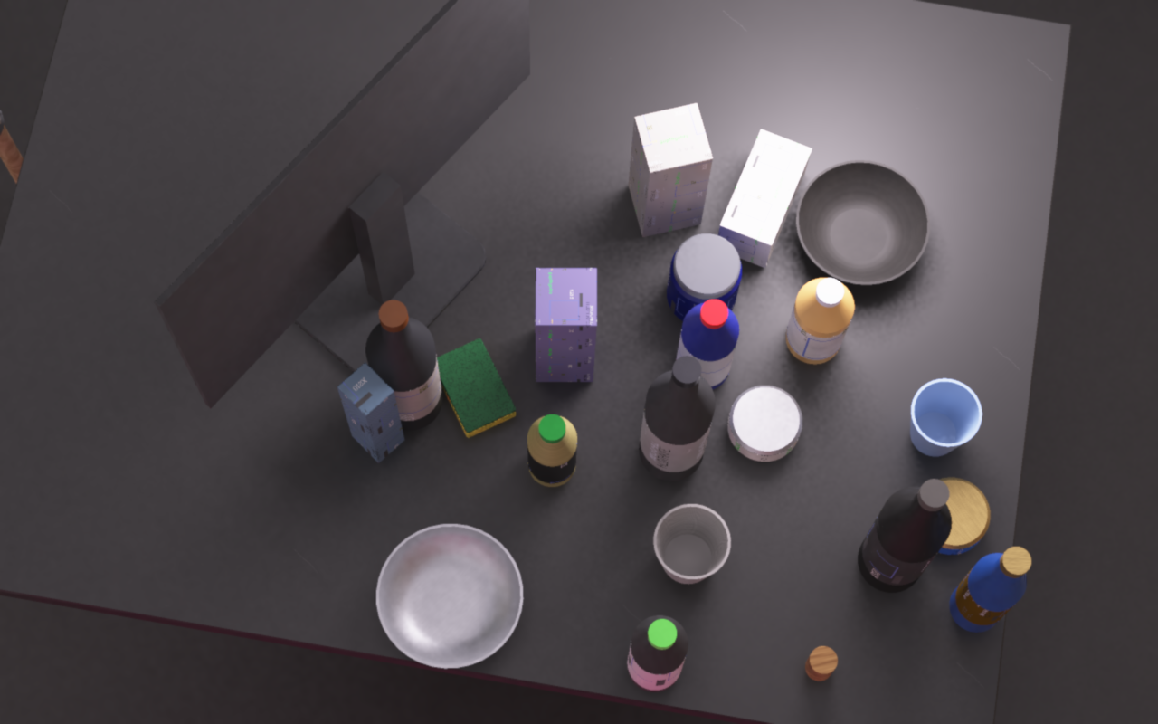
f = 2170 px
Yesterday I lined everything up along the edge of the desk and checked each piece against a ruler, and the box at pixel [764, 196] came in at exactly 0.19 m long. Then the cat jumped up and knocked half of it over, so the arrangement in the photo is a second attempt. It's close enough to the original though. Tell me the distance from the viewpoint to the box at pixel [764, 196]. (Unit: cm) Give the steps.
Real size = 19.0 cm (your figure)
Edges: (739, 254), (787, 139)
Size in the image = sqrt((787 - 739)**2 + (254 - 139)**2) = 125 px
Distance from the camera = focal length * real size / size in the image = 2170 * 19.0 / 125 = 329.8 cm
